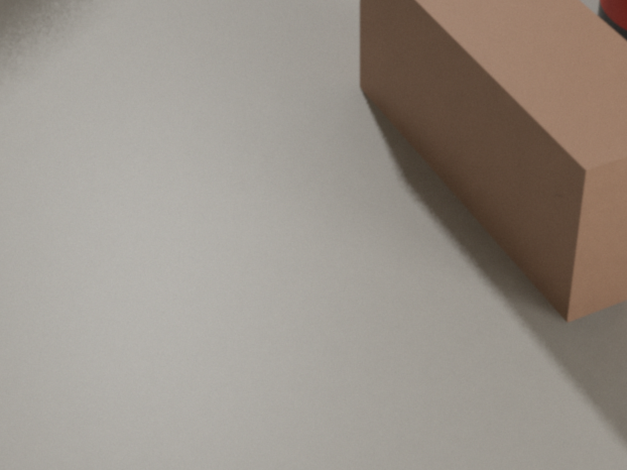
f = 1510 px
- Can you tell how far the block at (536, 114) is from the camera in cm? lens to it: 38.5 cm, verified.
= 38.5
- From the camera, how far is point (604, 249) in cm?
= 39
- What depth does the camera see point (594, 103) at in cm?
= 38.8
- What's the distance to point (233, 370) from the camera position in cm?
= 39.1
